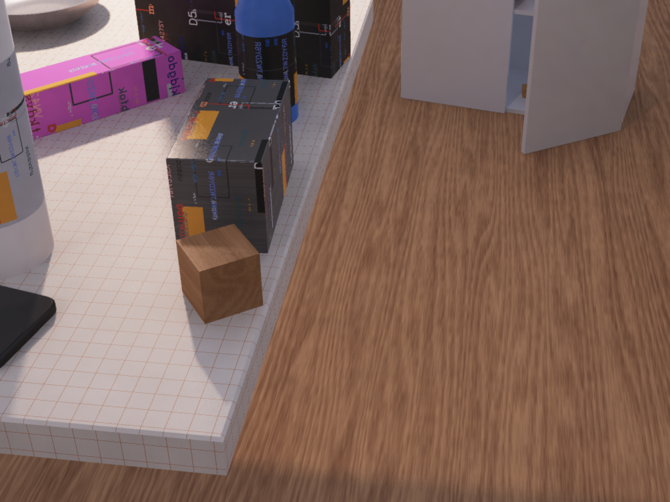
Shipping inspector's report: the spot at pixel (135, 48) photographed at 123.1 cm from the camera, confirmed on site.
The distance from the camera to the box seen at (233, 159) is 90.5 cm.
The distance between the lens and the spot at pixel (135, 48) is 123.1 cm.
